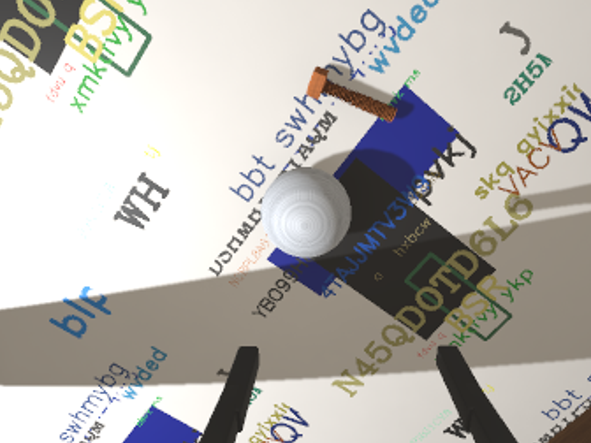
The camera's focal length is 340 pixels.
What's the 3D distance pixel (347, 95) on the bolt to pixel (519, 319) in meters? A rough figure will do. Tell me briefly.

About 0.26 m.

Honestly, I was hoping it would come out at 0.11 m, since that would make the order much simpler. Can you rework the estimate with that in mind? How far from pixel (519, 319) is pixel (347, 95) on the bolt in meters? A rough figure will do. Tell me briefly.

roughly 0.26 m

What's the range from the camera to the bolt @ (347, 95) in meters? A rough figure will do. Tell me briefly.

Estimated at 0.25 m.

